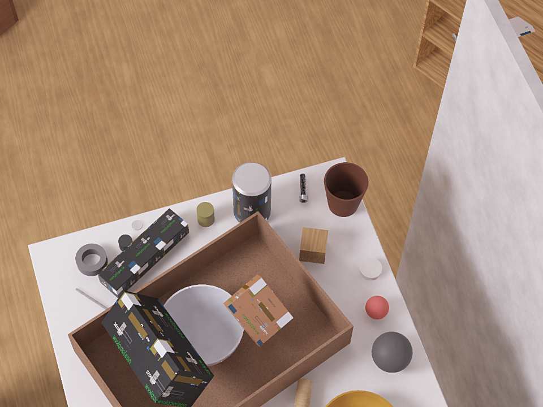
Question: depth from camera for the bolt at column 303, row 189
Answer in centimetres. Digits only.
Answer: 204

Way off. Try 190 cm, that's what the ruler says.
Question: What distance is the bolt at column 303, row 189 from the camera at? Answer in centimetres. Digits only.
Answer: 190

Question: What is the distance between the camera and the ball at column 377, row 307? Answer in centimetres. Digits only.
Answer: 177

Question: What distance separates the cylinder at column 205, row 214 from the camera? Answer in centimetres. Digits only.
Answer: 185

